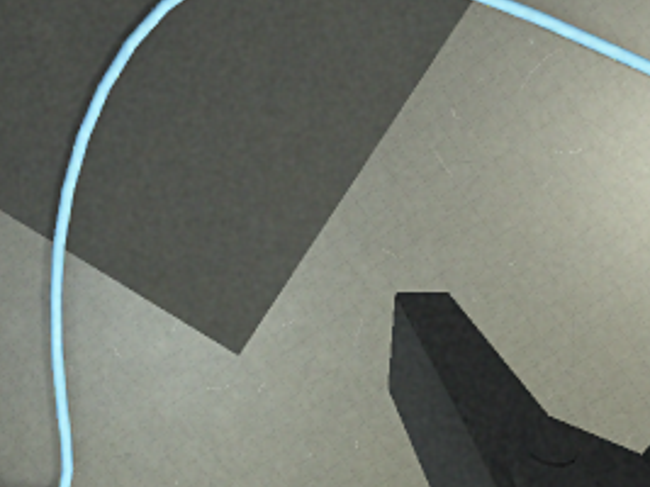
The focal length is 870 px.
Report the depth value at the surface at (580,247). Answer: 39.9 centimetres
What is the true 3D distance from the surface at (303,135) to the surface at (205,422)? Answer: 14.4 centimetres
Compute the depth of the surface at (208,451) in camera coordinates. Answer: 42.1 centimetres
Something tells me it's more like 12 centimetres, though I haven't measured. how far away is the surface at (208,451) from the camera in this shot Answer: 42.1 centimetres
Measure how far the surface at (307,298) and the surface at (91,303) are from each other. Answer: 10 centimetres
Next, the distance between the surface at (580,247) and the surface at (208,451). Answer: 19.2 centimetres
